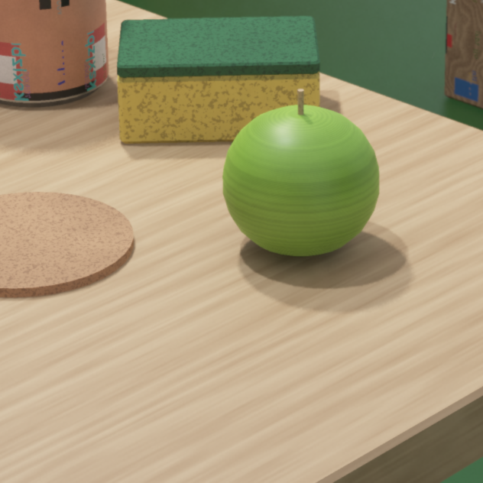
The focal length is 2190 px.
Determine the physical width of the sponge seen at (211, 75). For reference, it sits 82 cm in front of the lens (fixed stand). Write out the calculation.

Distance ≈ 82.0 cm (your figure)
Endpoints: (118, 81), (319, 77)
Apparent size = √((319 - 118)² + (81 - 77)²) = 201 px
Physical size = distance · apparent size / focal length = 82.0 · 201 / 2190 = 7.5 cm
